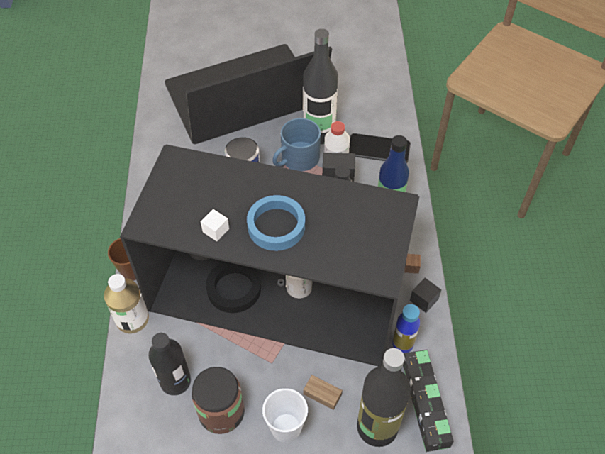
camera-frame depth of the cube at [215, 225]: 1.213 metres
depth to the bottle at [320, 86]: 1.561 metres
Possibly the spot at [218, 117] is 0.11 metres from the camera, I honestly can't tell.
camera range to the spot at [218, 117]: 1.653 metres
